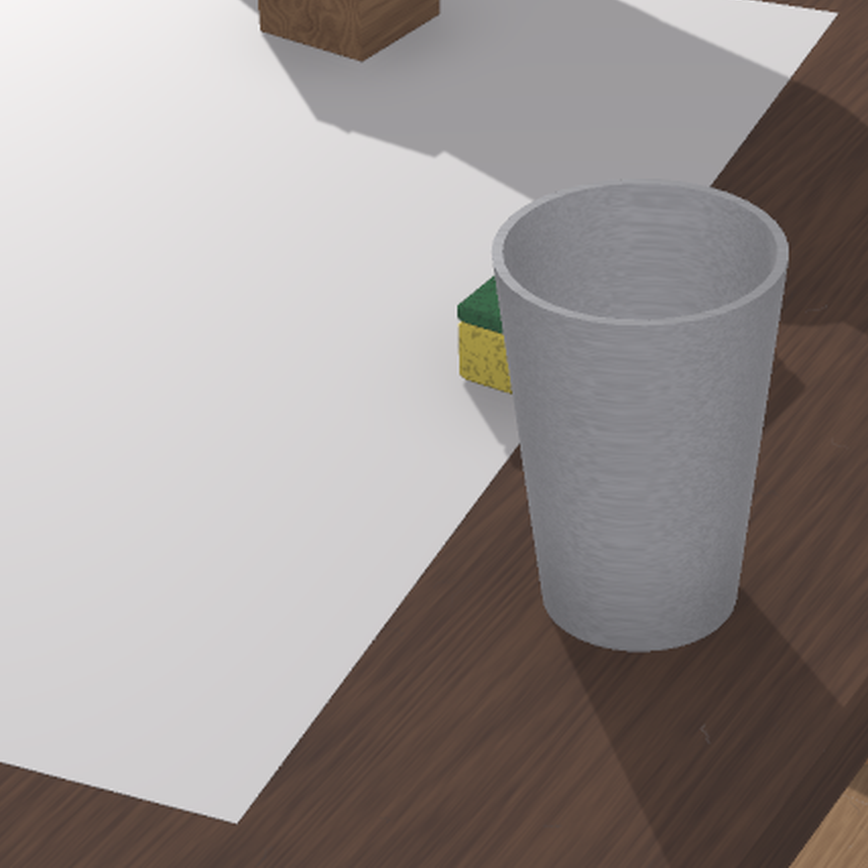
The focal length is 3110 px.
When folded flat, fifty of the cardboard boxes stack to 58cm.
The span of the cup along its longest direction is 13.1cm.
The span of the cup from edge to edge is 6.8cm.
